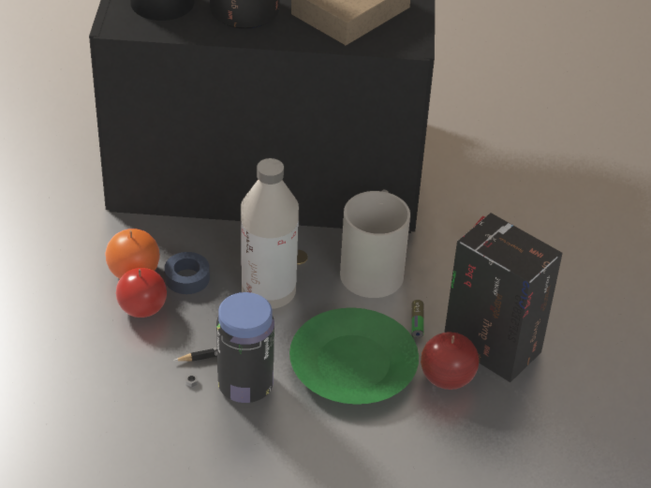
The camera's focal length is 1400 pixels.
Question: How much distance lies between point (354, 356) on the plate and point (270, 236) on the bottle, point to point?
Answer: 17 cm

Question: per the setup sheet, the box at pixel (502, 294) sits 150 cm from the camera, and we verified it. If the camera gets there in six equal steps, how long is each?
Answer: 25 cm

